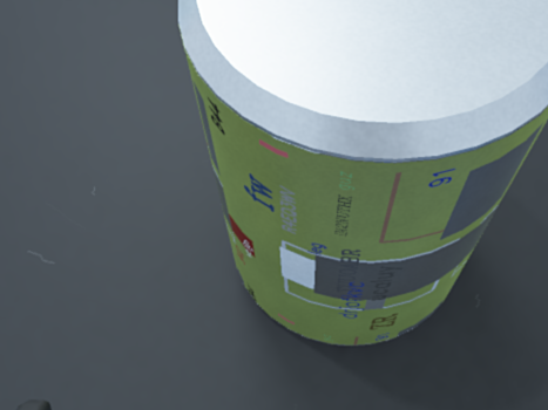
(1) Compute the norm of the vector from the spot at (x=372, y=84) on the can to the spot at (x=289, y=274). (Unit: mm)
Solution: The segment joining the spot at (x=372, y=84) on the can and the spot at (x=289, y=274) has a length of 63 mm.
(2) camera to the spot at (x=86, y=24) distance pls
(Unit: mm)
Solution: The spot at (x=86, y=24) has a depth from the camera of 258 mm.
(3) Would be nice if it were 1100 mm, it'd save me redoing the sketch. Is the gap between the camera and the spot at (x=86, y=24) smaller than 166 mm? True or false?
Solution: false
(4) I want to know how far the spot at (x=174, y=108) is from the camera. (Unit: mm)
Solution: Along the camera's viewing axis, the spot at (x=174, y=108) is 234 mm out.
